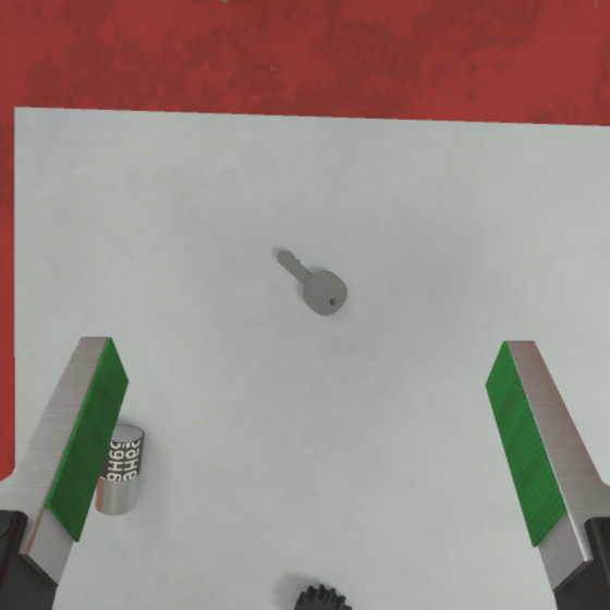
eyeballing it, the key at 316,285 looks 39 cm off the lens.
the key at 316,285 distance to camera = 28.6 cm
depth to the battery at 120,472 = 31.9 cm
